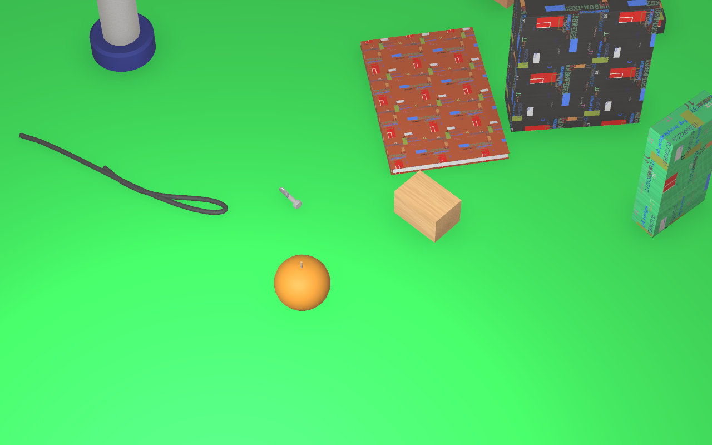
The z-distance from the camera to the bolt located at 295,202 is 2.15m.
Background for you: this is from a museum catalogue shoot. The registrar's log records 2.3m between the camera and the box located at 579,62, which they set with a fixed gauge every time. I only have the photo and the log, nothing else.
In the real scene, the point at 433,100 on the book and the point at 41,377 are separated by 0.66m, point to point.
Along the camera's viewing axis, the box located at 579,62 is 2.3m out.
